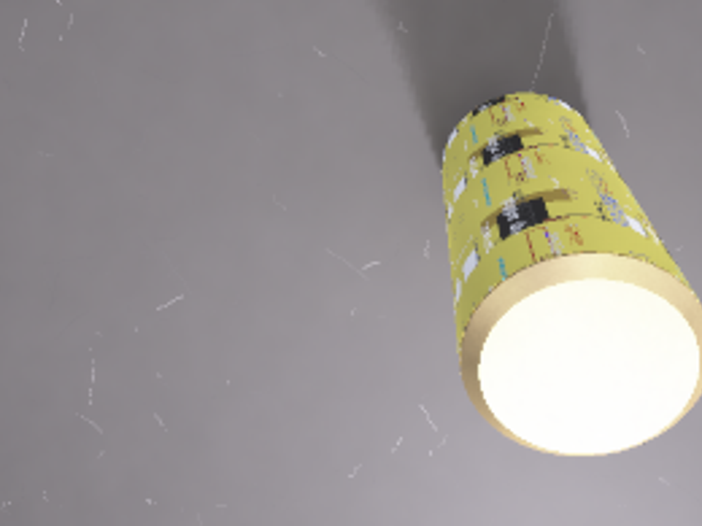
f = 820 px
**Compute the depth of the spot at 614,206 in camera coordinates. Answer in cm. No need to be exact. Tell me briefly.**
Around 20 centimeters.

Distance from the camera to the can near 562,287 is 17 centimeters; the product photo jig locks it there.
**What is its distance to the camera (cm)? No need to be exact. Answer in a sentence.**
It's 17 centimeters away.

